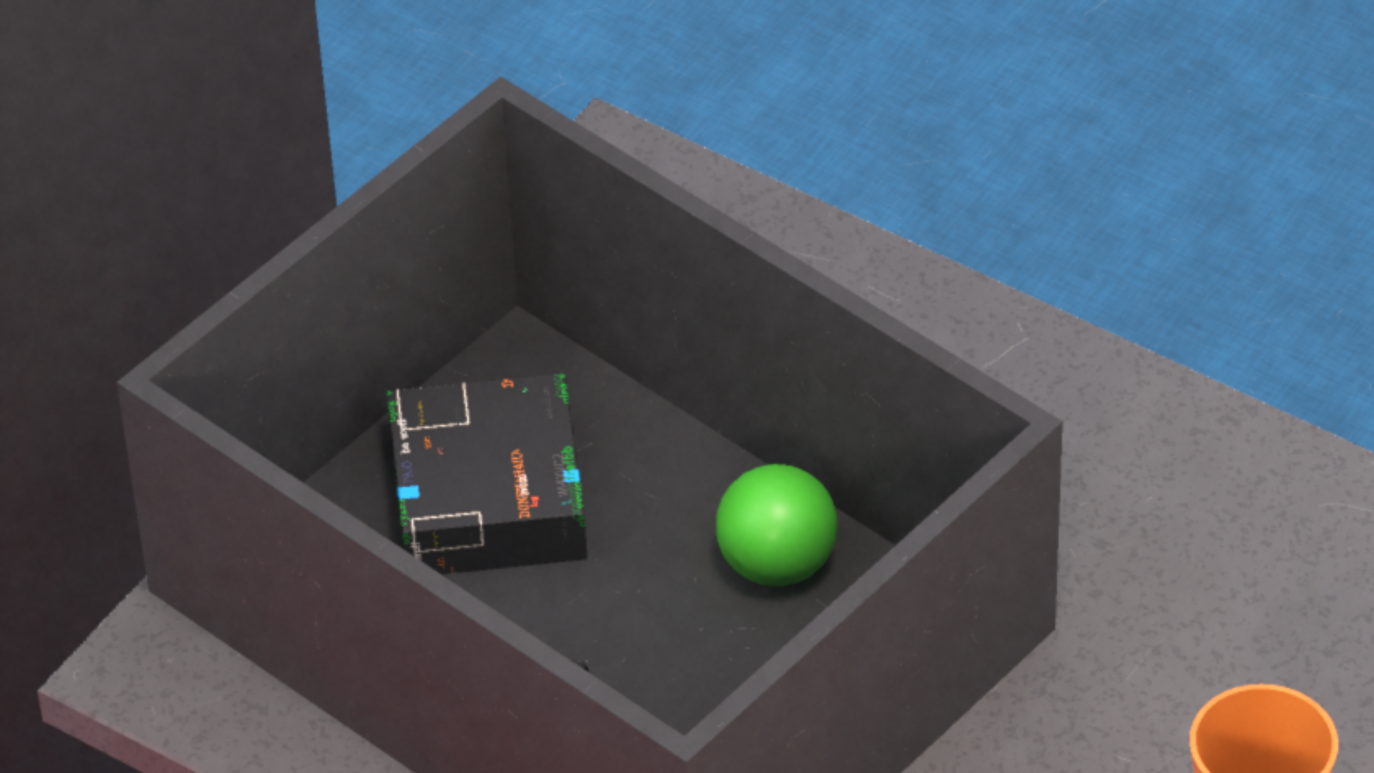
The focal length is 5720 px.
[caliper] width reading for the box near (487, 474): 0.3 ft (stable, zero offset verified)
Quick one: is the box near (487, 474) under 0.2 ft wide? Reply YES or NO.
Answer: NO
